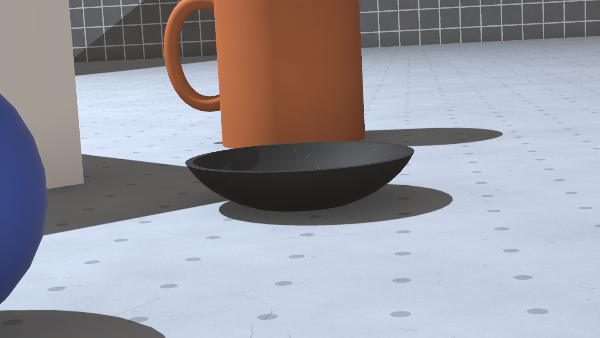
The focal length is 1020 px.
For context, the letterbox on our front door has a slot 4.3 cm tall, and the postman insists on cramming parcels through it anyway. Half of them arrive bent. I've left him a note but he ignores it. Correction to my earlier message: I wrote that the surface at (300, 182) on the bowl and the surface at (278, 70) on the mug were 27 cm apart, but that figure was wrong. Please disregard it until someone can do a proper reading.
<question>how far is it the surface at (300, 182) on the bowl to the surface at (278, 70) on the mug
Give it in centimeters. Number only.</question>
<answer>23</answer>
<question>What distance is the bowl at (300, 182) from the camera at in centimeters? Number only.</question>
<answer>37.3</answer>
